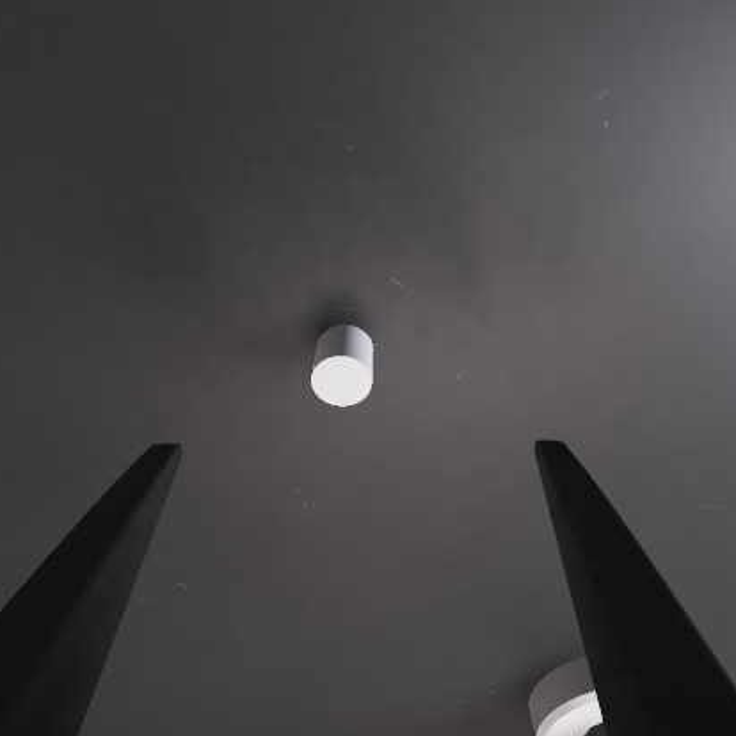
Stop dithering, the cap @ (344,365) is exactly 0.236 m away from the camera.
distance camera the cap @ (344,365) 0.236 m
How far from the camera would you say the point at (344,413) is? 0.285 m
